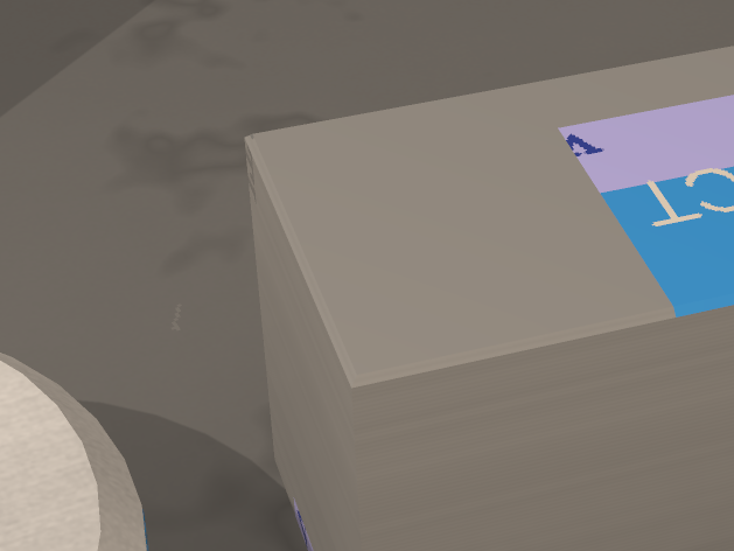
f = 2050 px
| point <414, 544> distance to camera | 8.2 in. |
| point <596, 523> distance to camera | 8.5 in. |
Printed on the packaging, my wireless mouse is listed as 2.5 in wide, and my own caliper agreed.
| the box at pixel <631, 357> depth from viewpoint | 8 in. |
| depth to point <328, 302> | 8 in. |
